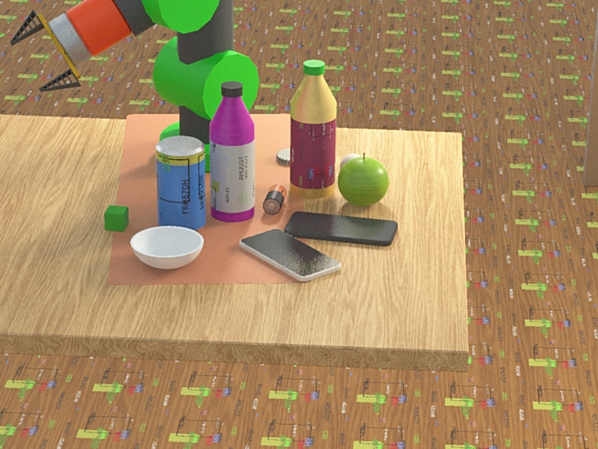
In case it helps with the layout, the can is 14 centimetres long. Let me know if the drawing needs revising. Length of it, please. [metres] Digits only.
0.14

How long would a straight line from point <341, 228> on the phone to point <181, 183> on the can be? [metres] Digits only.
0.26

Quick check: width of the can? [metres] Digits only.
0.07

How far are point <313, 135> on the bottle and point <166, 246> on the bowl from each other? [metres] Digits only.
0.32

